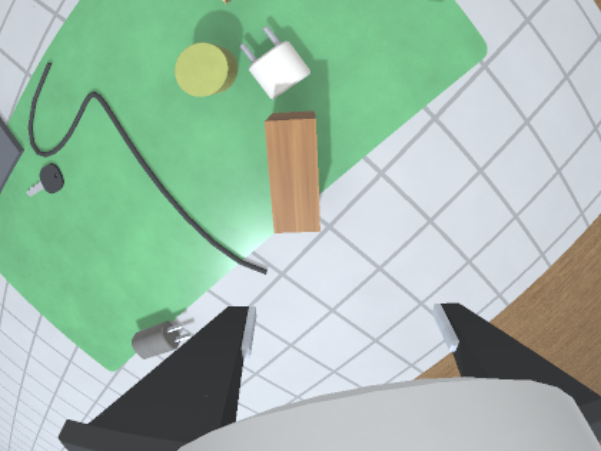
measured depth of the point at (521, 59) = 213 millimeters
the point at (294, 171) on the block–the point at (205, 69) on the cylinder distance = 84 millimeters
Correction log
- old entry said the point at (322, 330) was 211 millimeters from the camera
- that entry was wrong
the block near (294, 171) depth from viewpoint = 209 millimeters
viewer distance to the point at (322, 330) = 317 millimeters
